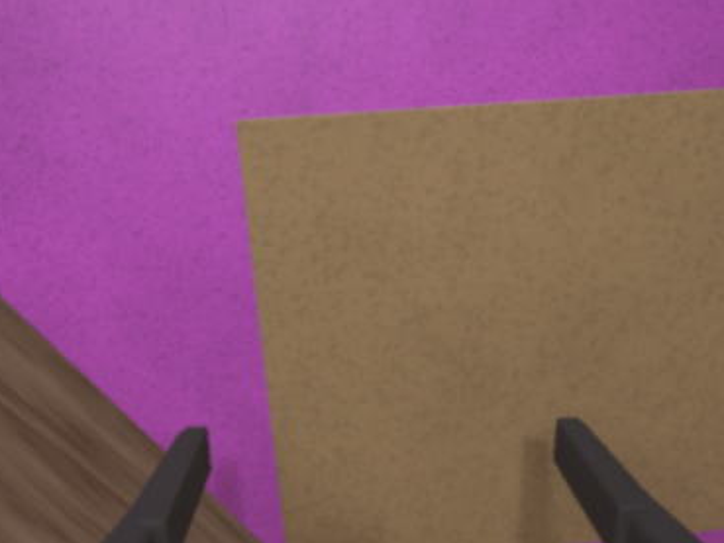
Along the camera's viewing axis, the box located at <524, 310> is 168 millimeters out.
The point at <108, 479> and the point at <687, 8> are 519 millimeters apart.
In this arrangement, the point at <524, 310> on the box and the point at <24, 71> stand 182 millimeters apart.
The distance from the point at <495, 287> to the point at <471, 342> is 20 millimeters.
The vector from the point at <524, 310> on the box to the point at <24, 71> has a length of 182 millimeters.
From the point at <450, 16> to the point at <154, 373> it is 168 millimeters.
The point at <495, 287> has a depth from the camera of 165 millimeters.
